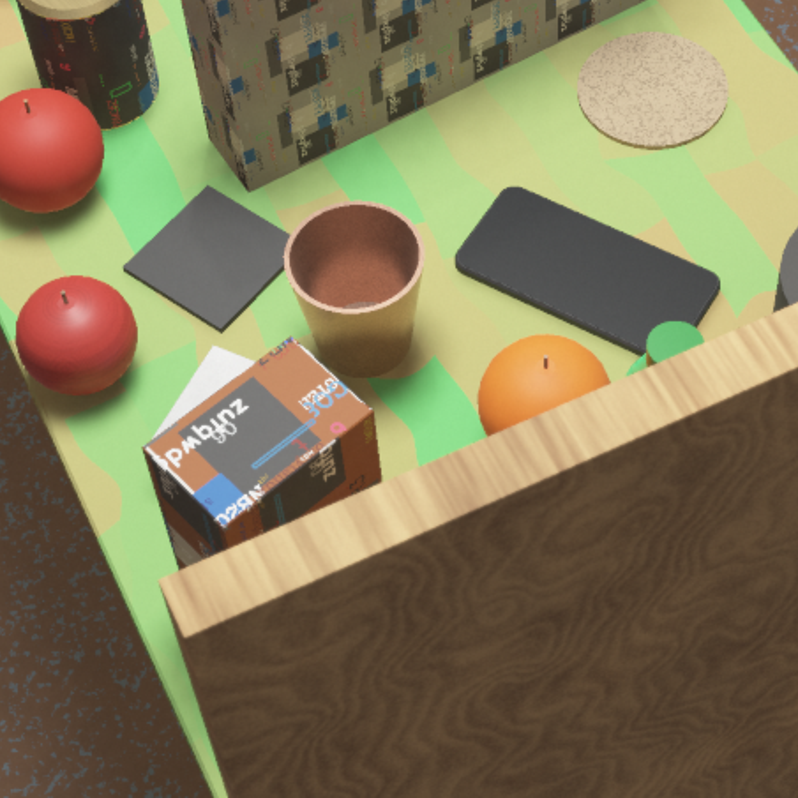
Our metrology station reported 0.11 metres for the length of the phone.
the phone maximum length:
0.11 metres
